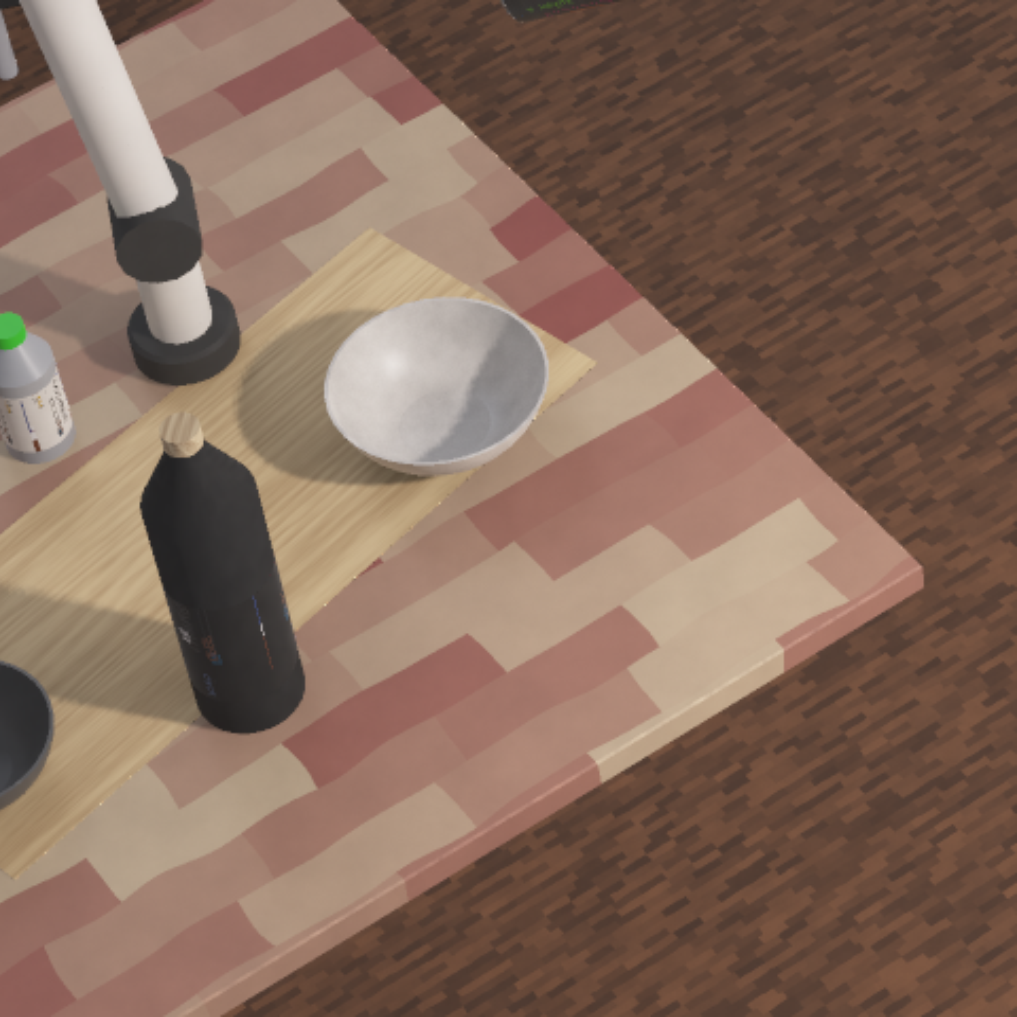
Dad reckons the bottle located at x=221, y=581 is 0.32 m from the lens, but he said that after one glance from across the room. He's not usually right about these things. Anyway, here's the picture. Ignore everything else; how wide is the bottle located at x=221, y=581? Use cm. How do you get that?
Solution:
Depth ≈ 255.7 cm
Edge pixels: (163, 586), (274, 558)
Size in pixels = √((274 − 163)² + (586 − 558)²) = 114 px
Focal length ≈ 3430 px
Real size = depth × size in pixels / focal length = 255.7 × 114 / 3430 = 8.5 cm
